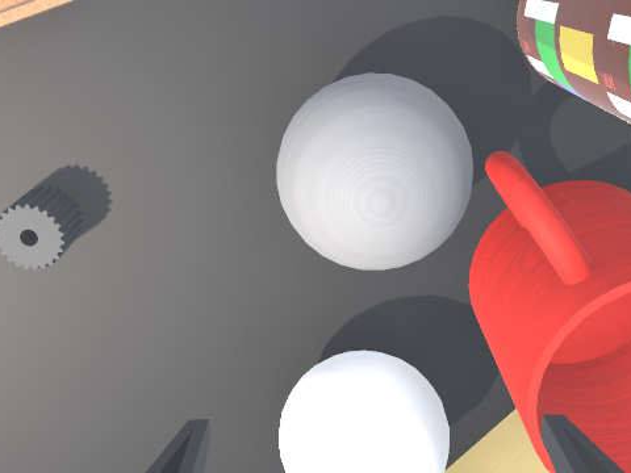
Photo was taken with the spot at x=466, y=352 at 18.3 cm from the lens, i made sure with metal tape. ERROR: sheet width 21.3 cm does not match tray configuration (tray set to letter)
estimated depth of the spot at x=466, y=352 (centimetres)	18.3
